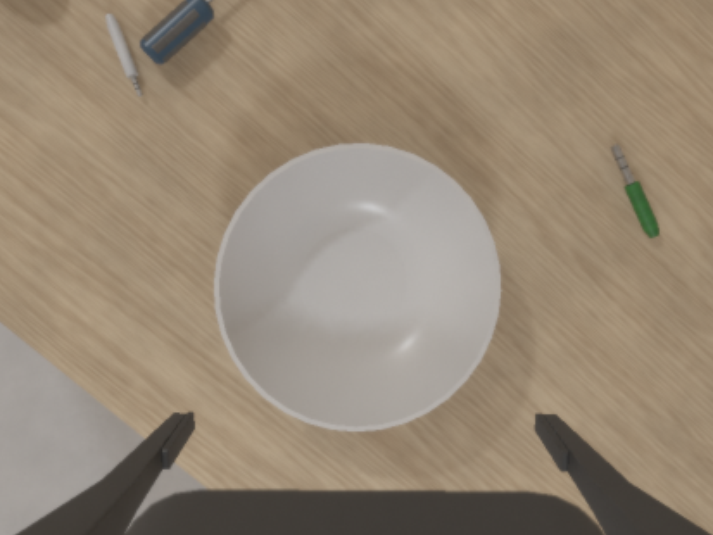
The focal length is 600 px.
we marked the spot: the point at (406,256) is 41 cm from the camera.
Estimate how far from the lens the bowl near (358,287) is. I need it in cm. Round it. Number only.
41

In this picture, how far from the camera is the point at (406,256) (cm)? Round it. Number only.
41

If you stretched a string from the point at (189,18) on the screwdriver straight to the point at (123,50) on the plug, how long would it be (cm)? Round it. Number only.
5

